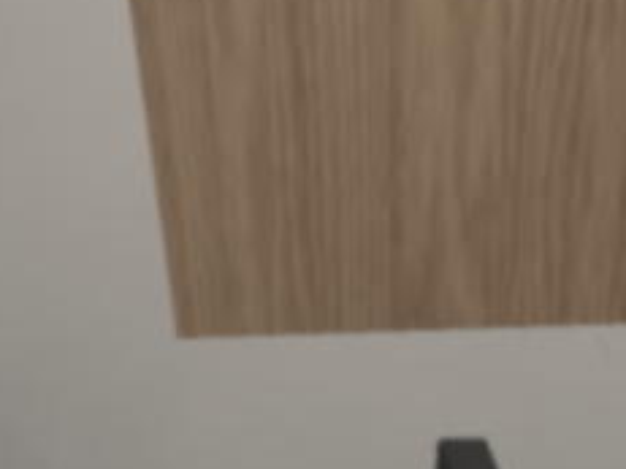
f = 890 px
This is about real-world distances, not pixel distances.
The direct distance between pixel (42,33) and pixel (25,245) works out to 11 cm.
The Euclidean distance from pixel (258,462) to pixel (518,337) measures 16.1 cm.
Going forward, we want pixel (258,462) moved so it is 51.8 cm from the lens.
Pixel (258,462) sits 50.7 cm from the camera.
